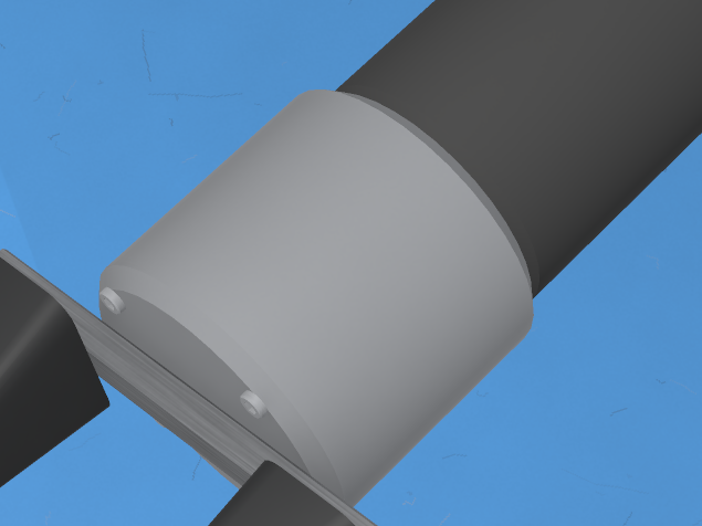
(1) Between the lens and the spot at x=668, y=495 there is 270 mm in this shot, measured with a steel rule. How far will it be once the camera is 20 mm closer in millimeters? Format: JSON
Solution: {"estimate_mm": 250}
